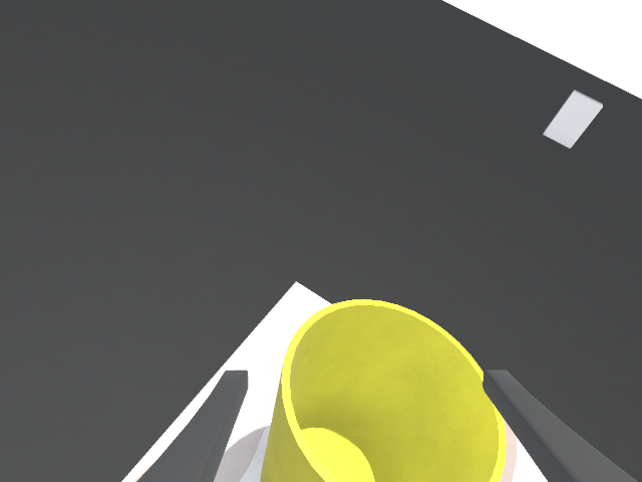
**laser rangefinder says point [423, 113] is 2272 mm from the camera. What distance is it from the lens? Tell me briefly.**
Point [423, 113] has a depth from the camera of 2272 mm.

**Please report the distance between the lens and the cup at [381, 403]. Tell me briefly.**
In camera coordinates, the cup at [381, 403] has a depth of 242 mm.

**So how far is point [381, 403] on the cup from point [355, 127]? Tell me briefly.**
Point [381, 403] on the cup and point [355, 127] are 1819 mm apart.

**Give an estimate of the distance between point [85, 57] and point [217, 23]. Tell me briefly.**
The straight-line distance between point [85, 57] and point [217, 23] is 760 mm.

